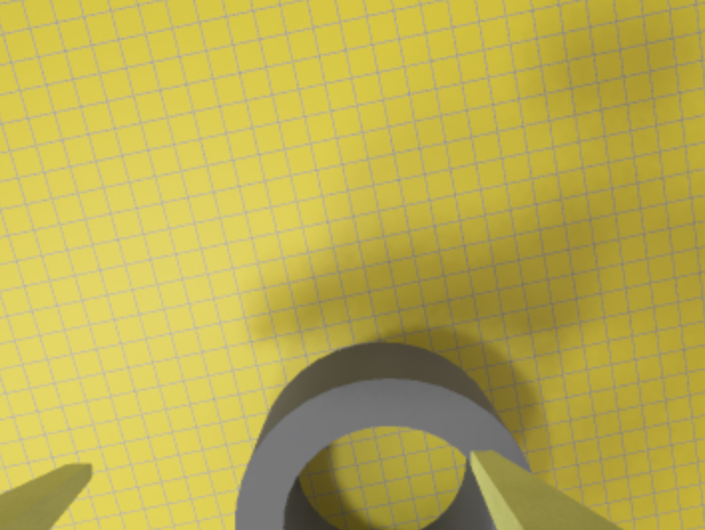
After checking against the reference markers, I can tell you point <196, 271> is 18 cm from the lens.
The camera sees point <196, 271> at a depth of 18 cm.
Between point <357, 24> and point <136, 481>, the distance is 16.7 cm.
